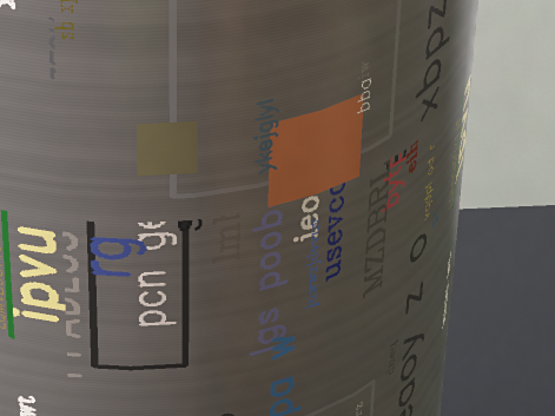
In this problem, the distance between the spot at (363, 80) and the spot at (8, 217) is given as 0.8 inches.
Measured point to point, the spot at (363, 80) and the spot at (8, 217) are 0.8 inches apart.
